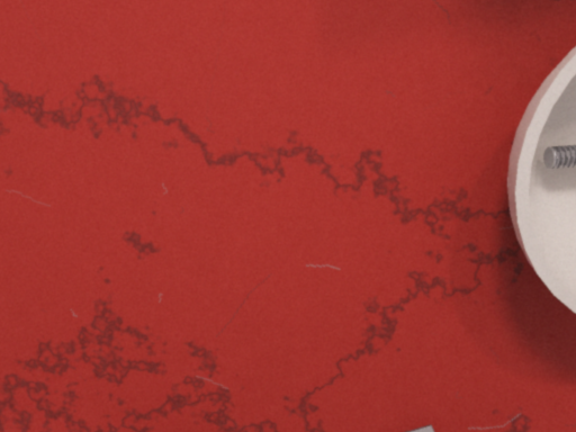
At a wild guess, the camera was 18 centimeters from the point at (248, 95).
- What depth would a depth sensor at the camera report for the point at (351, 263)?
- 15.1 centimeters
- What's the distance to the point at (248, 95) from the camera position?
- 13.9 centimeters
